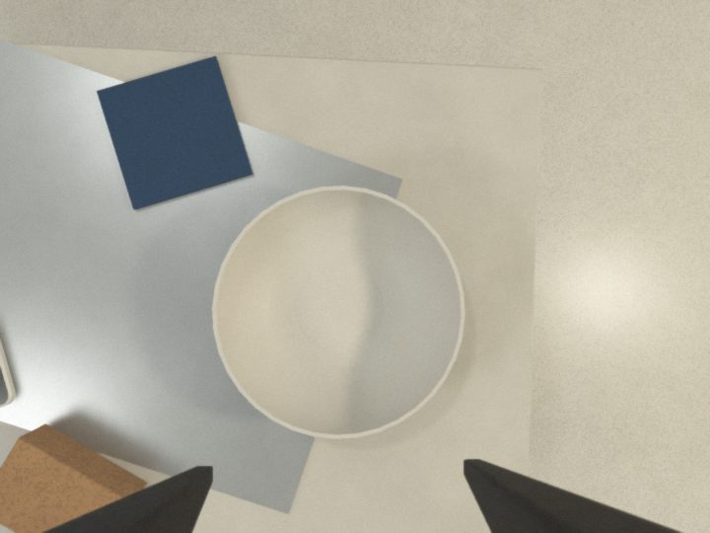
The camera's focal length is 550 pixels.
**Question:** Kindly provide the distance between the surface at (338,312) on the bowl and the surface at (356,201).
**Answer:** 9.6 cm

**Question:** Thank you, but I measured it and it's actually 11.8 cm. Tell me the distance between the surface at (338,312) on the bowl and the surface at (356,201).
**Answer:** 11.8 cm

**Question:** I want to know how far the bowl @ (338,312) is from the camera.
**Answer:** 57.1 cm

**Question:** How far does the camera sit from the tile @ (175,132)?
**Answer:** 56.6 cm

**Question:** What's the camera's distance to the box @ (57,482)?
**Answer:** 51.7 cm

